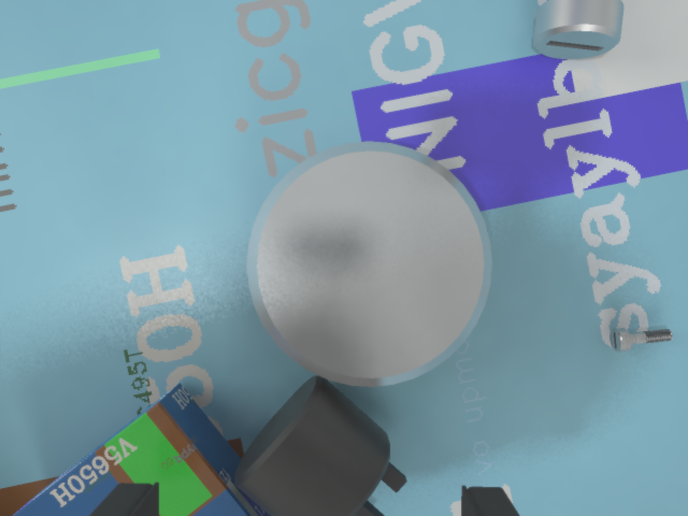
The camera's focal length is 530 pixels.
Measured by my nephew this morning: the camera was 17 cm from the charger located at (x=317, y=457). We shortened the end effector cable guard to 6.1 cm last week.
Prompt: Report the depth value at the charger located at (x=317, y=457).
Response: 17 cm.

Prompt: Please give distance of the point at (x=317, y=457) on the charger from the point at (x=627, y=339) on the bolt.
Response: Roughly 12.8 cm.

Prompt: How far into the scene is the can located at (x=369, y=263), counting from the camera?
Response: Roughly 17.8 cm.

